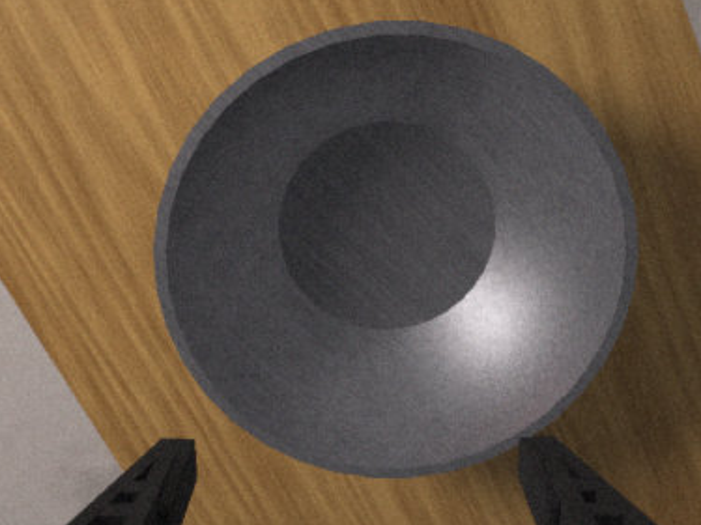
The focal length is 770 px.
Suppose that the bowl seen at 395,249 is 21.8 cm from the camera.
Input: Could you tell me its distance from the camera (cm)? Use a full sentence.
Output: The camera sees the bowl seen at 395,249 at a depth of 21.8 cm.
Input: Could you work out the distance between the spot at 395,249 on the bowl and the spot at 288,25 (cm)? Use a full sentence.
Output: A straight line from the spot at 395,249 on the bowl to the spot at 288,25 would be 6.8 cm long.
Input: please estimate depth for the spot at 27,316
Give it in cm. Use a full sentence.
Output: The spot at 27,316 is at a depth of 22.8 cm.
